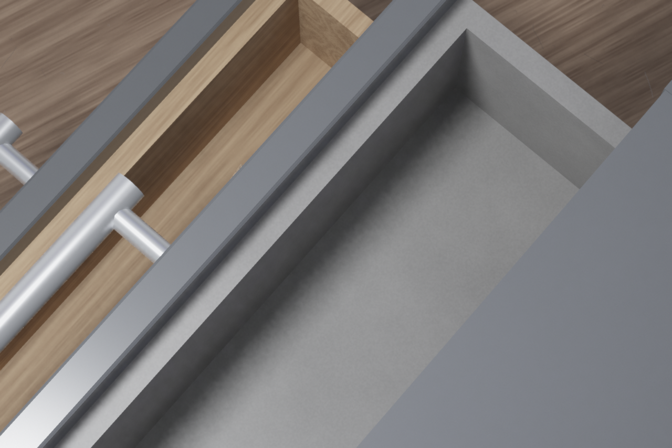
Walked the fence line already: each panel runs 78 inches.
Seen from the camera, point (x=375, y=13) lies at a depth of 33.7 inches.
